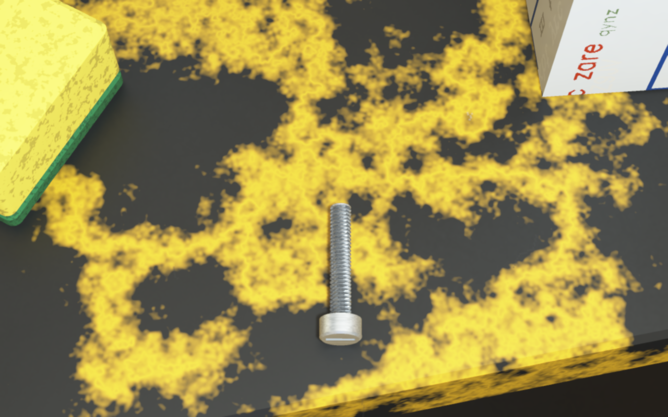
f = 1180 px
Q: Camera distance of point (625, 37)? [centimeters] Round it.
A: About 32 centimeters
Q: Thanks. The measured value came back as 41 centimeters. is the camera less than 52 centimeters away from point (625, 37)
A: Yes
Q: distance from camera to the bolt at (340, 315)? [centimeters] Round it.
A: About 39 centimeters
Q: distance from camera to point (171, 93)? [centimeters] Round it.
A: About 45 centimeters
